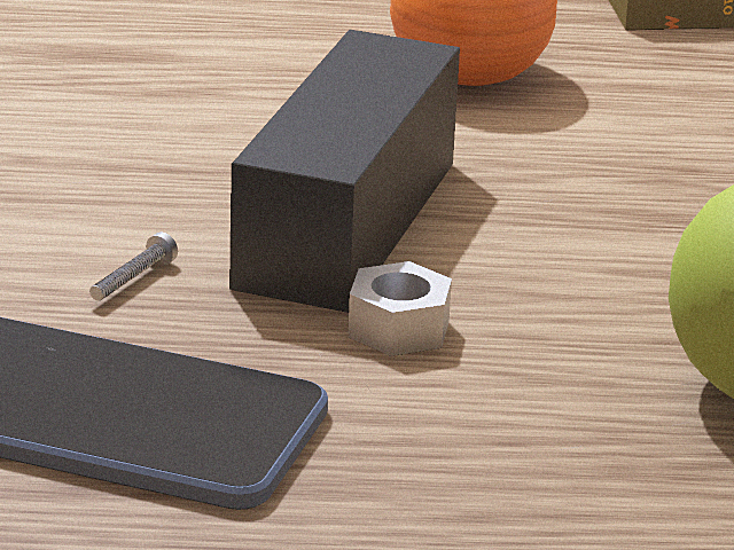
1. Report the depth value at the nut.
Approx. 87.3 cm.
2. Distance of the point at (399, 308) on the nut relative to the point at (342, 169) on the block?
Approx. 5.4 cm.
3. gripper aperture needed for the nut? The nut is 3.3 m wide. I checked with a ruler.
3.3 m can't be right. It looks like about 3.3 cm.
